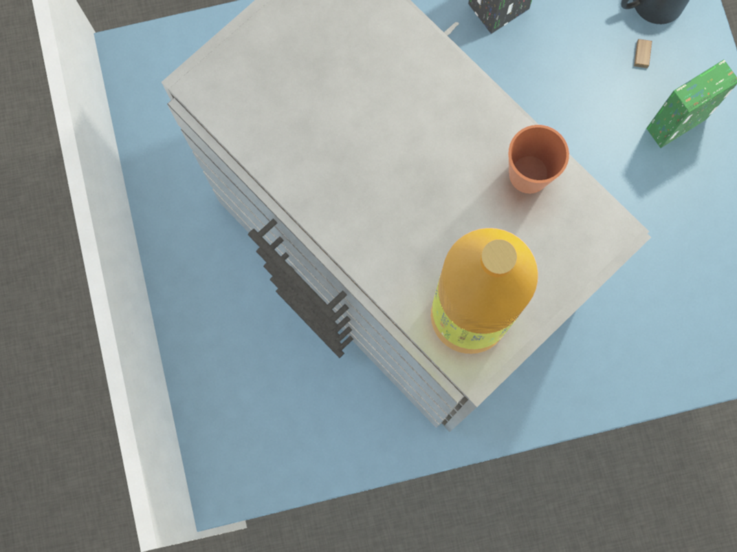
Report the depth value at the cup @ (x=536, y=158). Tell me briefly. That's 1294 mm.
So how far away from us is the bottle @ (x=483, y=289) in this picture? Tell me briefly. The depth is 994 mm.
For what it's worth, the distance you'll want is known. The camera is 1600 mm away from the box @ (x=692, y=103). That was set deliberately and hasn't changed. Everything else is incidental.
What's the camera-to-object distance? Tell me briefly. The stated value is 1600 mm.
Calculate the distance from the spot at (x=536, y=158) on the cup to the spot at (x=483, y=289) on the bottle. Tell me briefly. 341 mm
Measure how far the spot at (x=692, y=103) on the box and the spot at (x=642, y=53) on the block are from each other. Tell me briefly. I get 211 mm.
